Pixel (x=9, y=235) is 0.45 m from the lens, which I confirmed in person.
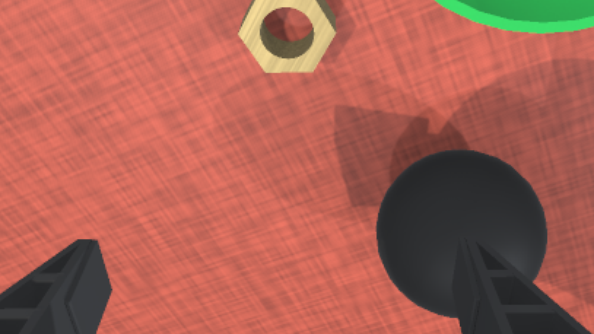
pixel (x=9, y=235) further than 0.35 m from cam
yes

